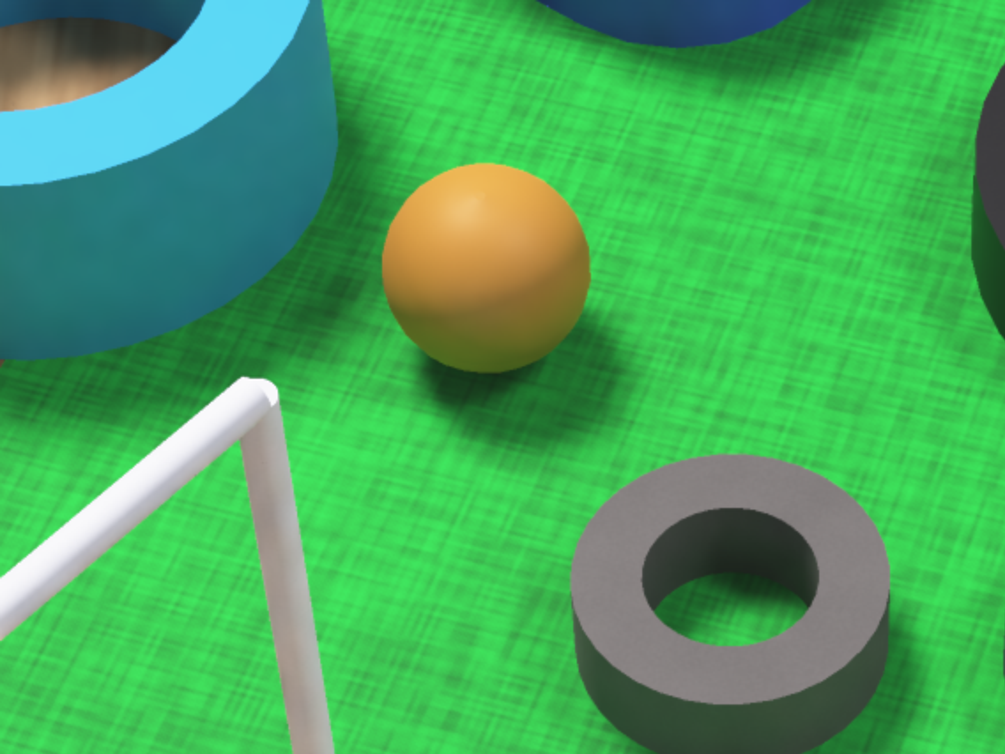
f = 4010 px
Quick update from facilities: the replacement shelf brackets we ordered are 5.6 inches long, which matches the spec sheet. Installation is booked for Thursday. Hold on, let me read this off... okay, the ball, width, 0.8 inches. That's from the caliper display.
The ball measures 0.8 inches across.
